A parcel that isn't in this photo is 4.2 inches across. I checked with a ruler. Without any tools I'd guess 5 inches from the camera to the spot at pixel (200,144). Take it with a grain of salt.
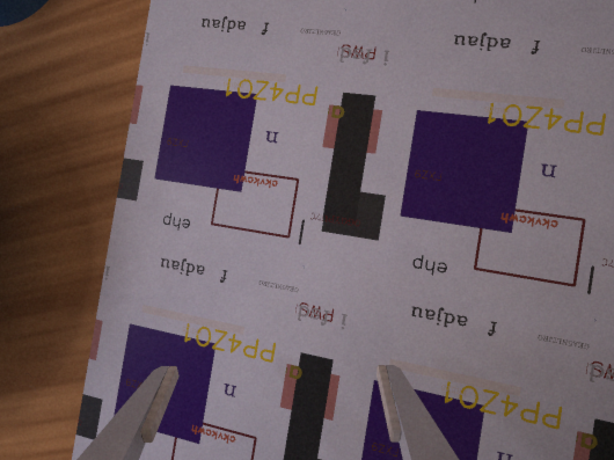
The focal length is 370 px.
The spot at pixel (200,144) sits 5.7 inches from the camera.
